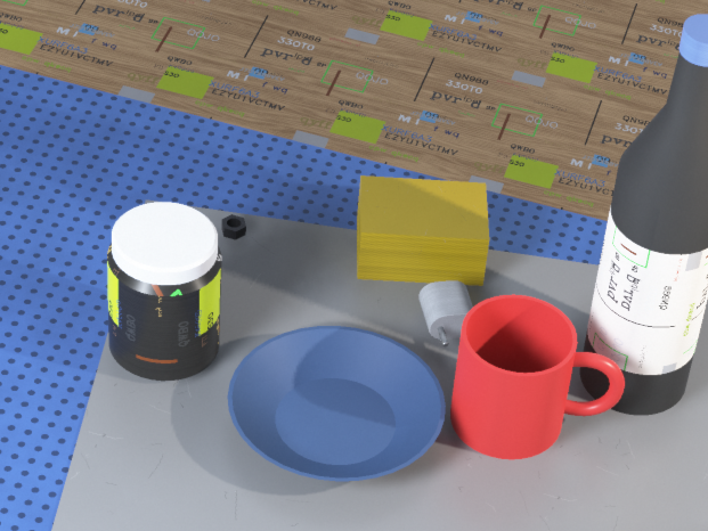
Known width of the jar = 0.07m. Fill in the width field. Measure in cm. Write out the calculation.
True span ≈ 7.0 cm, as given
There's nothing to calculate: the width is 7.0 cm.
